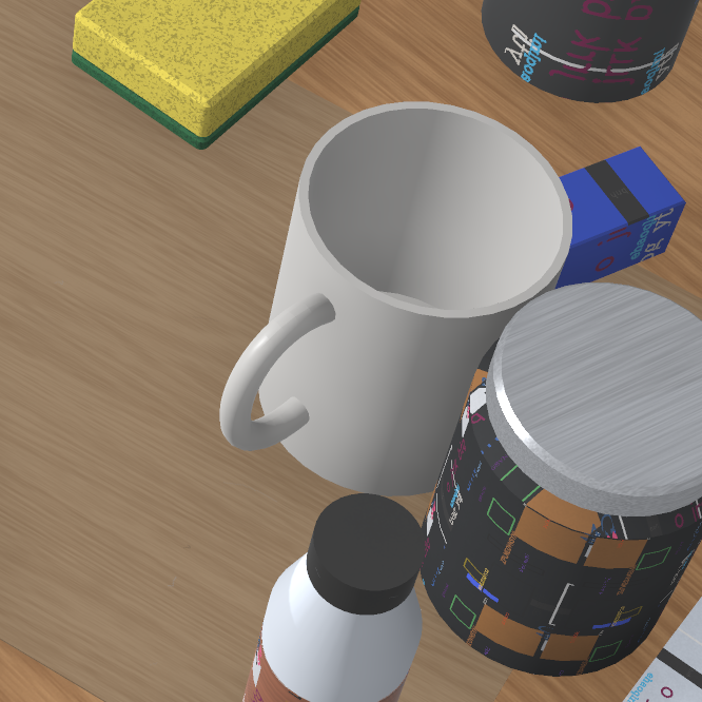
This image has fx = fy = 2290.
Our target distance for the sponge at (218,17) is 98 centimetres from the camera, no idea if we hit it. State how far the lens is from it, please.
approximately 85.5 centimetres

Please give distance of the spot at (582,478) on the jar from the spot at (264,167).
approximately 24.3 centimetres

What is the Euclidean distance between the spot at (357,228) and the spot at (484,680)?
approximately 16.1 centimetres

